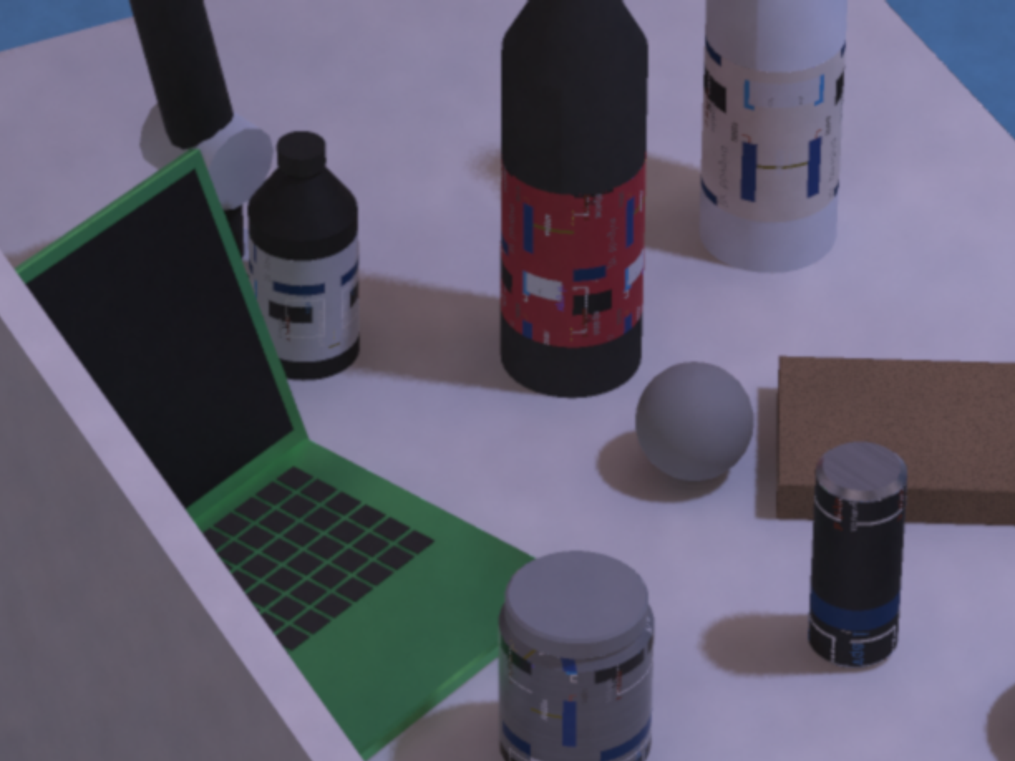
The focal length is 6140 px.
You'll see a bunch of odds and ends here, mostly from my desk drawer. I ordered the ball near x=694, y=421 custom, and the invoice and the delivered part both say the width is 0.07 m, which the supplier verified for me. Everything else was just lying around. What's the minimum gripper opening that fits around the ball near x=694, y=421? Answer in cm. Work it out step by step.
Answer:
True span = 7.0 cm (your figure)
So the width is 7.0 cm.
